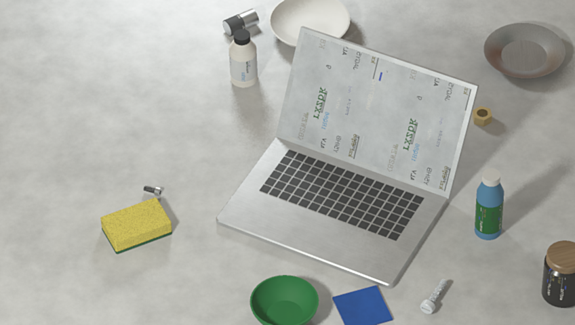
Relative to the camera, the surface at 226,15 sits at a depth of 13.3 feet.
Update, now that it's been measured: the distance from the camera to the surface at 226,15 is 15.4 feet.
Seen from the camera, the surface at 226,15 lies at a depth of 15.4 feet.
